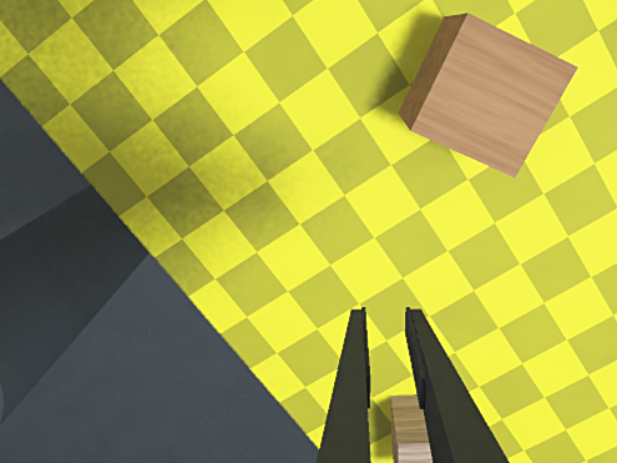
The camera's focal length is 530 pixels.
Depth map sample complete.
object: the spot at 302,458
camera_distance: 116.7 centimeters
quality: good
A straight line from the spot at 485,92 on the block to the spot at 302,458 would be 111.4 centimeters long.
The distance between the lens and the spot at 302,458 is 116.7 centimeters.
